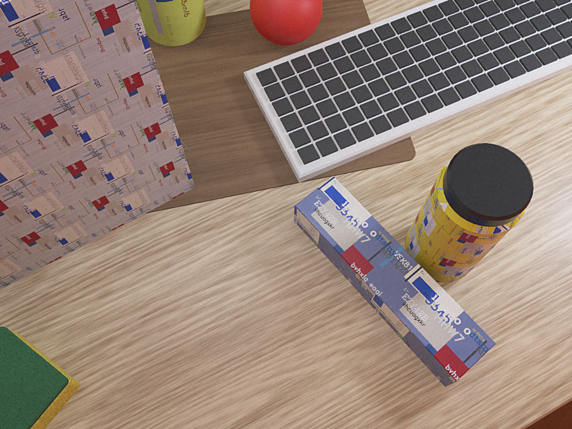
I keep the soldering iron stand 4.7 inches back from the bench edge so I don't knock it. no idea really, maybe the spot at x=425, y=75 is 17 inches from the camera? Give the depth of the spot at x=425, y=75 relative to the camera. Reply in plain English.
Its depth is about 23 inches.

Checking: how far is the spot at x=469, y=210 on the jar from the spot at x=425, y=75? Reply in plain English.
approx 9.3 inches

